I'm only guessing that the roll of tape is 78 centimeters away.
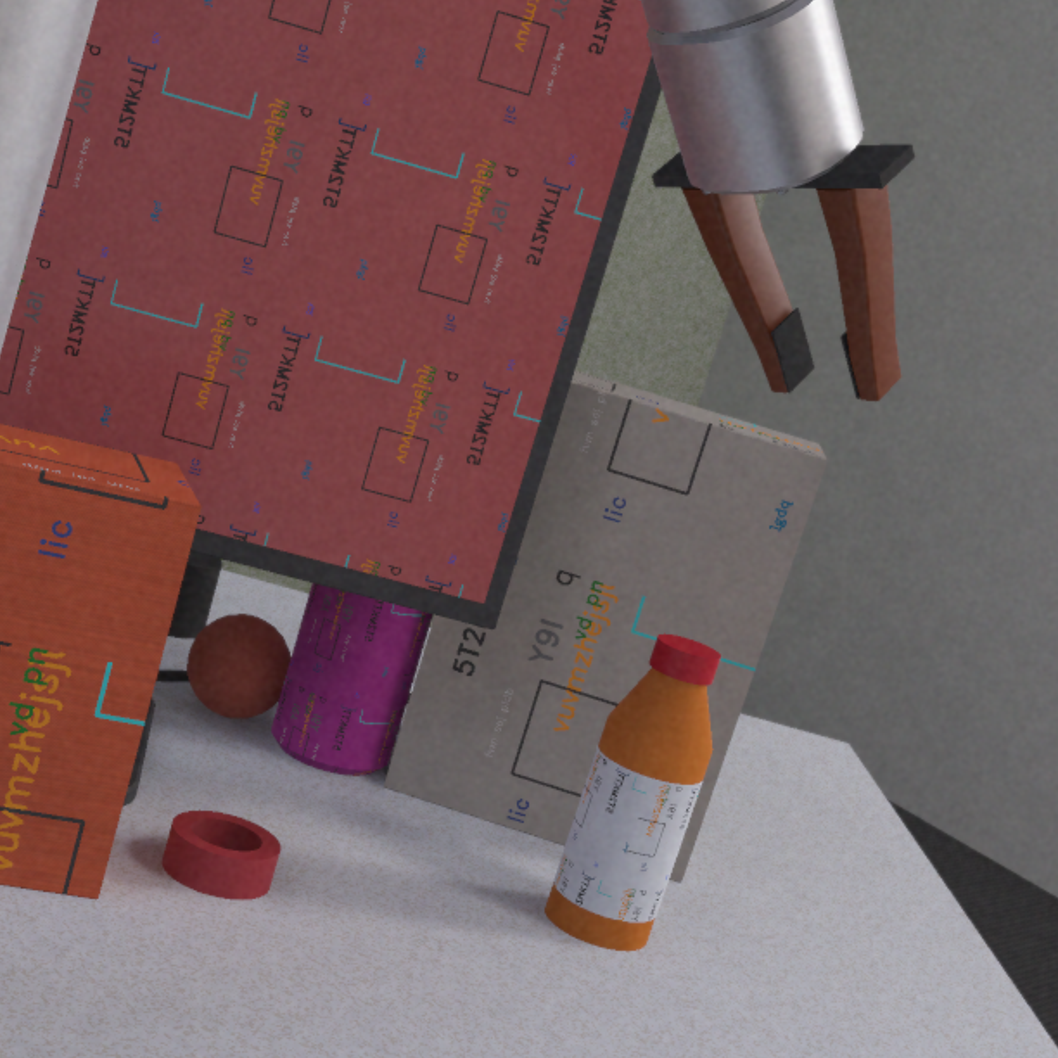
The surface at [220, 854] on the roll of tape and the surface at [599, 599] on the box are 26 centimeters apart.
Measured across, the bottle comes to 5 centimeters.
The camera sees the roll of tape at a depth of 82 centimeters.
